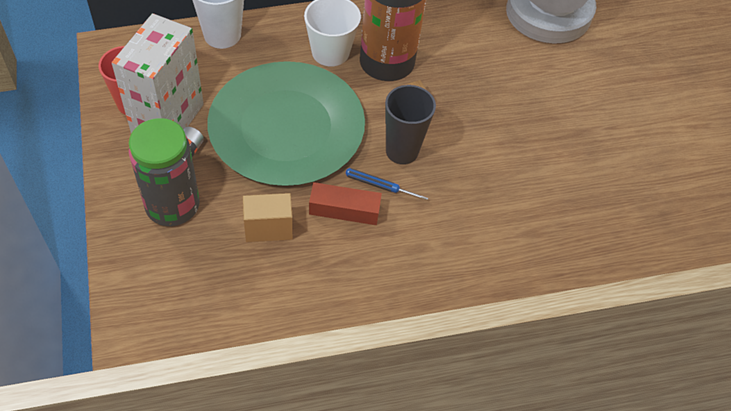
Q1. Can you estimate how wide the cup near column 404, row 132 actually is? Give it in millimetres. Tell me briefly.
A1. Close to 59 millimetres.

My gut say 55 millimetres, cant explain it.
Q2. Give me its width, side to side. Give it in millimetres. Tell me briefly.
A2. I'd say 59 millimetres.

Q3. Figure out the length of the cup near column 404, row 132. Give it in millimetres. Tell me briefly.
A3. Maybe 113 millimetres.

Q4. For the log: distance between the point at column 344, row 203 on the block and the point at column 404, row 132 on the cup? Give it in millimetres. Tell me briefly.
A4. My estimate is 126 millimetres.

